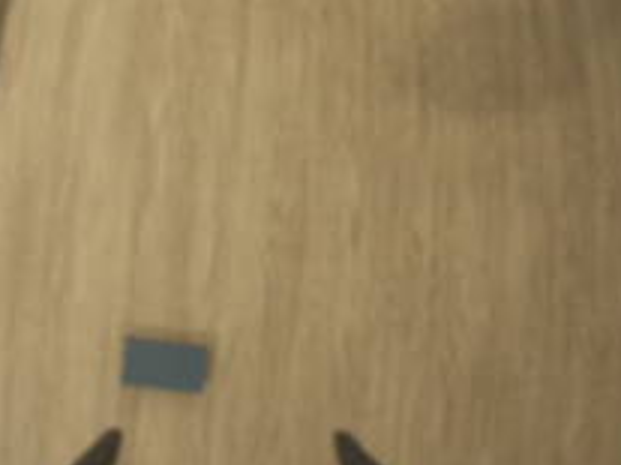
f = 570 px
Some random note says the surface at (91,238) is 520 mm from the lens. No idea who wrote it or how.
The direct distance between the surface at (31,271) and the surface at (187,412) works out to 165 mm.
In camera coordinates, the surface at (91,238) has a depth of 423 mm.
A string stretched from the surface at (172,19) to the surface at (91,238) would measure 199 mm.
